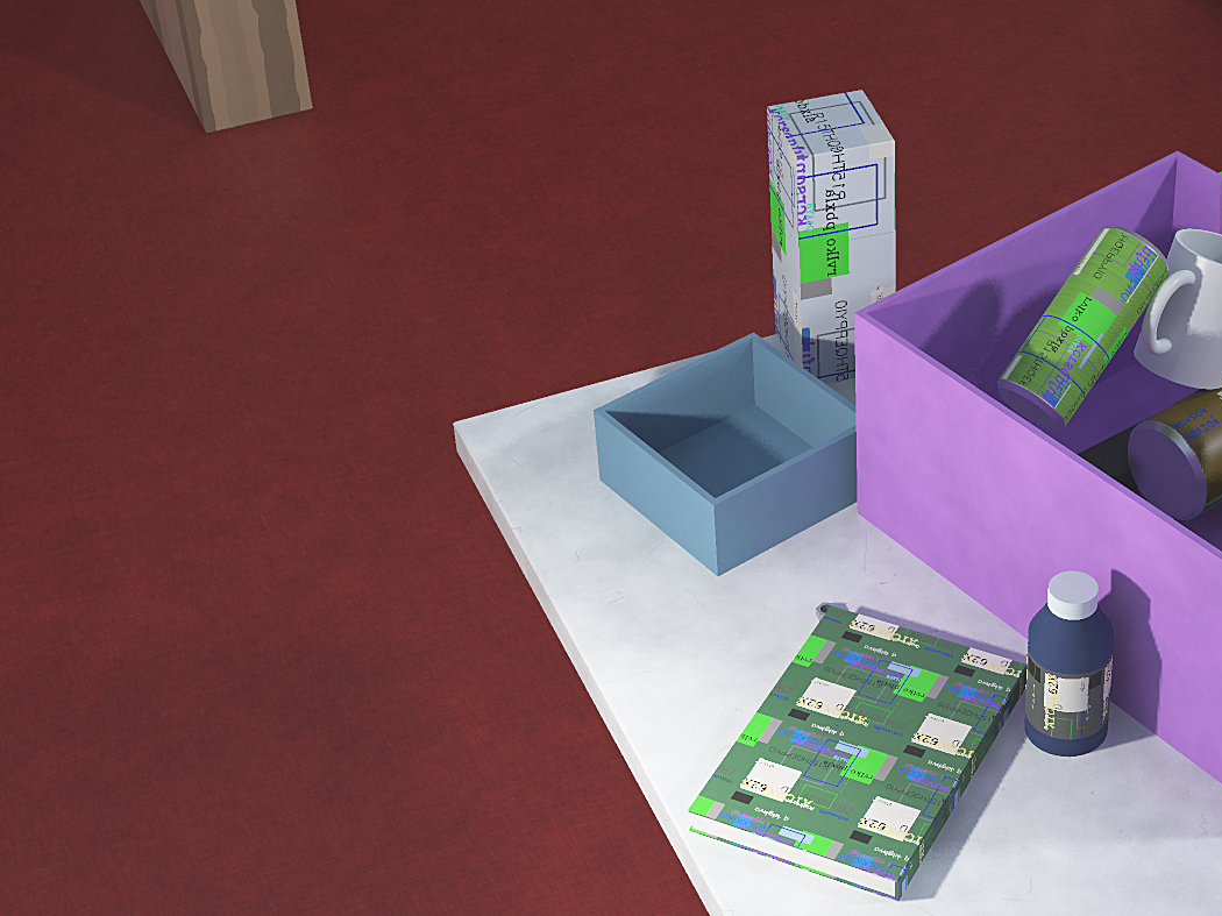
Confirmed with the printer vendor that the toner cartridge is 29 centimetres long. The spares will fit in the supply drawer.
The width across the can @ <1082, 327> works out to 5 centimetres.
